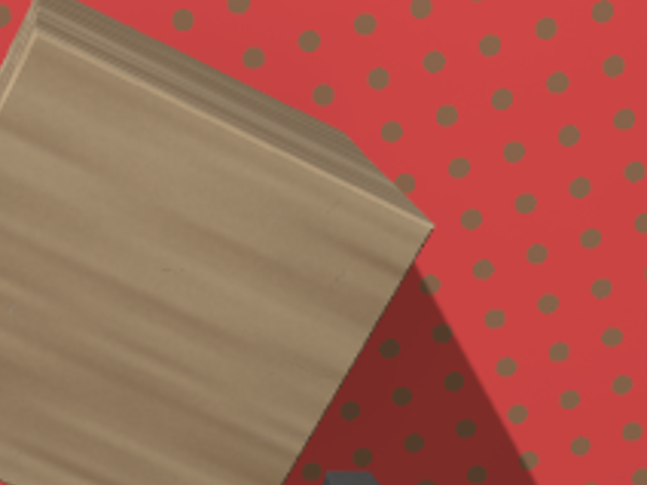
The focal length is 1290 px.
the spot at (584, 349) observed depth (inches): 9
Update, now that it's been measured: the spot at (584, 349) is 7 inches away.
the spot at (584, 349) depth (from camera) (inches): 7
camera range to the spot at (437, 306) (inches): 7
